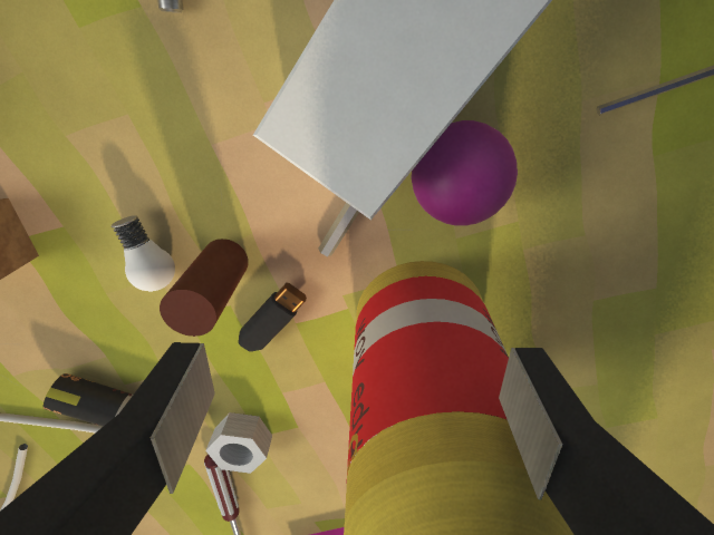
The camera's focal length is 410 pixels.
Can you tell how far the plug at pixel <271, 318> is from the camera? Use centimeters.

~20.4 centimeters.

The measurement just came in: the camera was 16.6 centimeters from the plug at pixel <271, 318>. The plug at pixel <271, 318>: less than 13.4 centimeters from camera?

Nope.

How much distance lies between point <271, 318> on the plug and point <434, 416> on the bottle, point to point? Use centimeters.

~9 centimeters.

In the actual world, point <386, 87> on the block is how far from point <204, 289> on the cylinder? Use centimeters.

~8.3 centimeters.

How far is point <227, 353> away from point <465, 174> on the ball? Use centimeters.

~13.4 centimeters.

